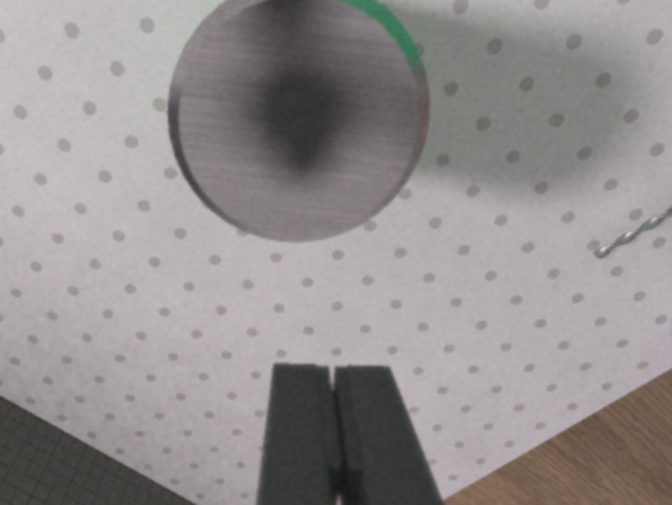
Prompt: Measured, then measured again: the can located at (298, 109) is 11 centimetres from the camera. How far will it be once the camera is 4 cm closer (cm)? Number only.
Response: 7

